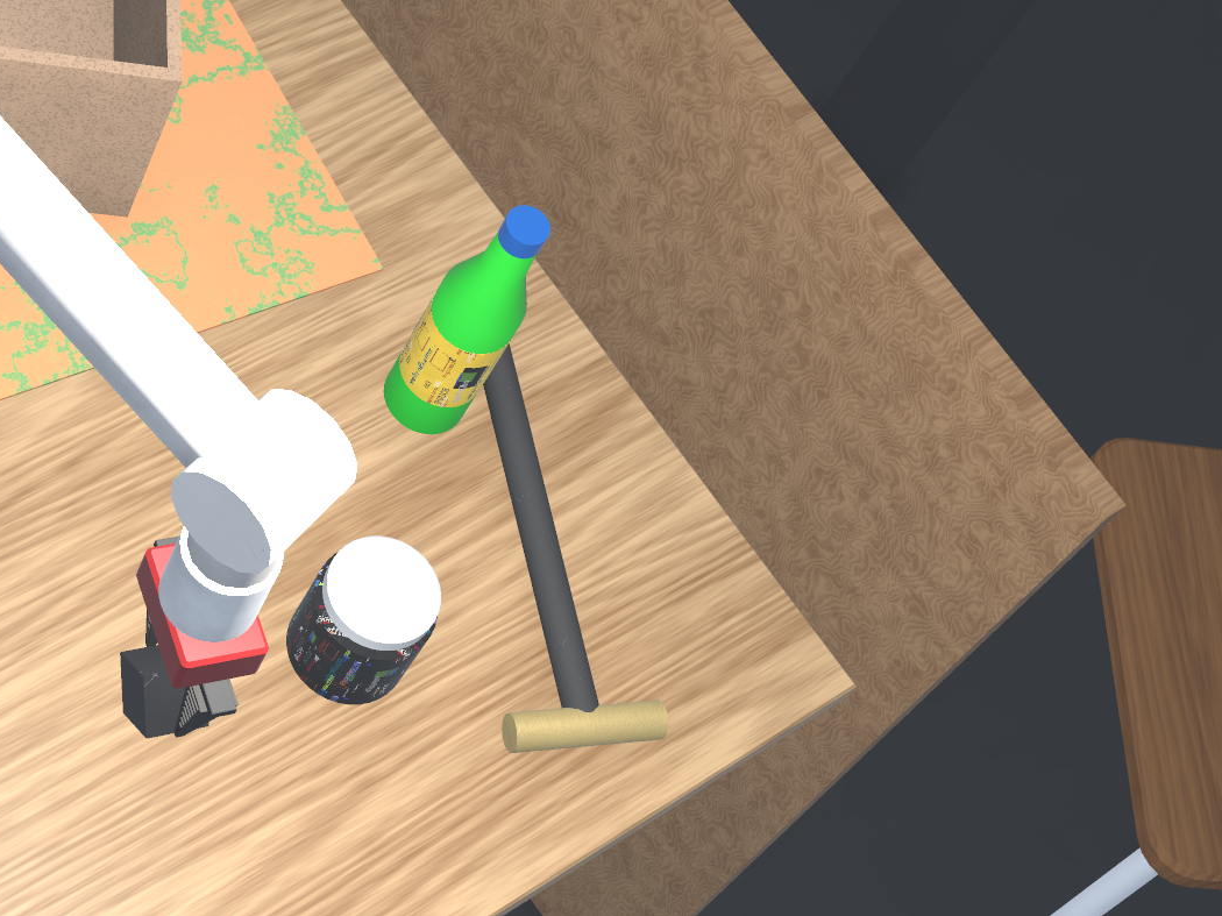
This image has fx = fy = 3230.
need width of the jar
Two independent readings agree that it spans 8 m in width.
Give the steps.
8 m can't be right, so I'll go by the picture.
Distance ≈ 207.9 cm
Opposite edges: (312, 585), (416, 654)
Size in pixels = √((416 - 312)² + (654 - 585)²) = 125 px
Actual size = distance × size in pixels / focal length = 207.9 × 125 / 3230 = 8.0 cm
